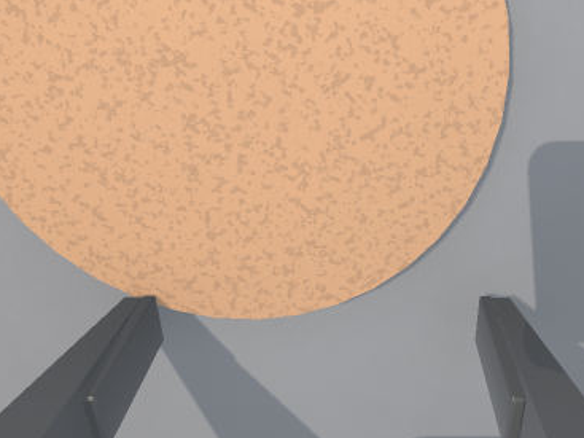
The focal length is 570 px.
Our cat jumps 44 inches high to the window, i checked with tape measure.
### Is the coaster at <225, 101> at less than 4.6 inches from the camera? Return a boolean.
true

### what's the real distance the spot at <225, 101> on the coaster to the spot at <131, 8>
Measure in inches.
0.8

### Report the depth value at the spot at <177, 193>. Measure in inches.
4.2

